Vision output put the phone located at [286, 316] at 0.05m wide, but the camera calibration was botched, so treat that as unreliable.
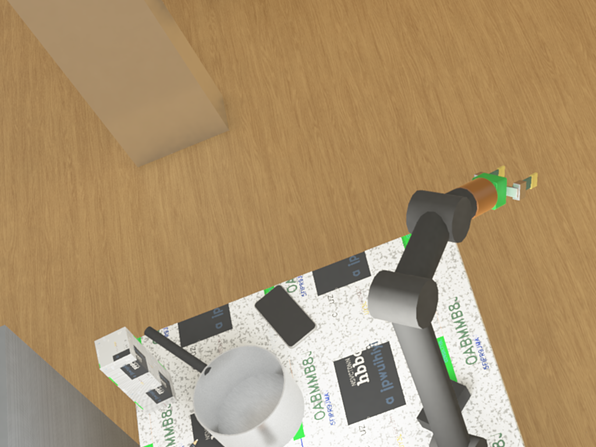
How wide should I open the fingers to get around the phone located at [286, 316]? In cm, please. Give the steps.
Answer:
Distance ≈ 255.9 cm
Edge pixels: (272, 327), (299, 305)
Size in the image = sqrt((299 - 272)^2 + (327 - 305)^2) = 35 px
Focal length ≈ 1190 px
Physical size = distance * size in the image / focal length = 255.9 * 35 / 1190 = 7.5 cm
